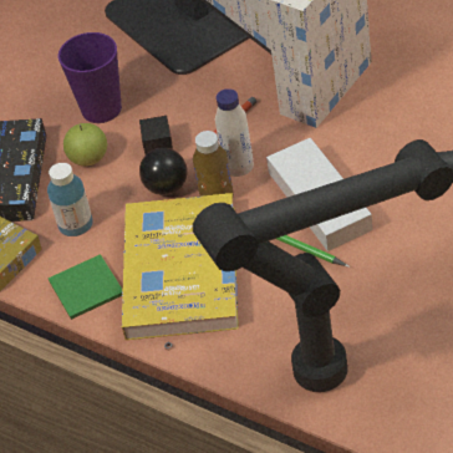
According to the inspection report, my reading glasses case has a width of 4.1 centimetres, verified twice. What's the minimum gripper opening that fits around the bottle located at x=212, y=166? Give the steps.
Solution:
Depth ≈ 211.6 cm
Edge pixels: (194, 167), (227, 162)
Size in the image = √((227 − 194)² + (167 − 162)²) = 33 px
Focal length ≈ 1570 px
Physical size = depth × size in the image / focal length = 211.6 × 33 / 1570 = 4.4 cm
